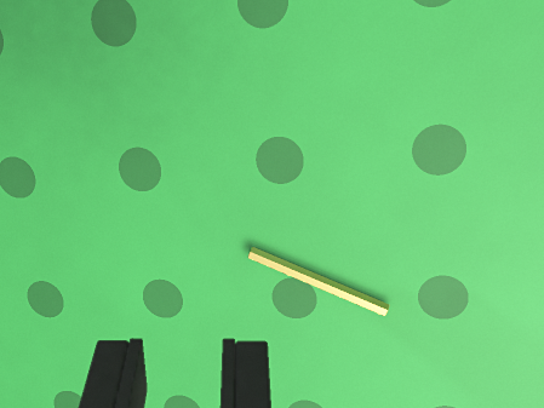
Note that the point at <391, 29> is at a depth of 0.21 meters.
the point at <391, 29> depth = 0.21 meters
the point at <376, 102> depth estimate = 0.22 meters
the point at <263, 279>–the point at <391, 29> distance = 0.11 meters
